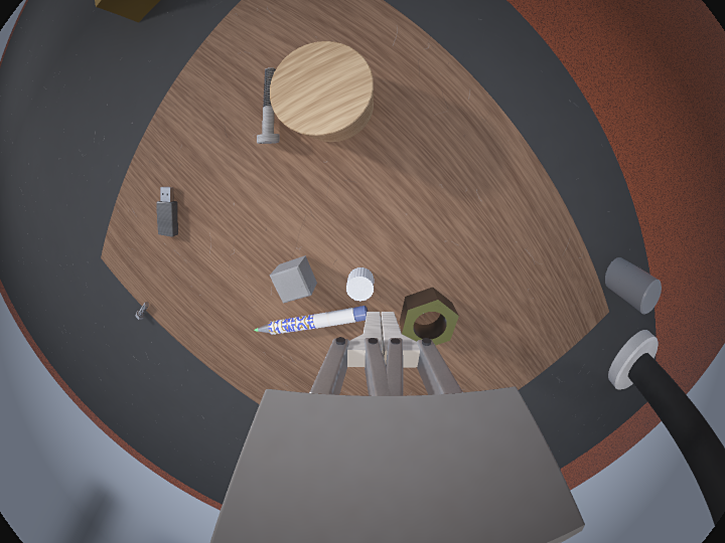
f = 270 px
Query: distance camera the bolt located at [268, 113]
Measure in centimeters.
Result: 14.5 cm
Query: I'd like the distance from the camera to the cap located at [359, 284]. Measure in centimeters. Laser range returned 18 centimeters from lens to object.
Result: 18 cm
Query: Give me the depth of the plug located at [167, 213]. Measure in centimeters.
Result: 17.3 cm
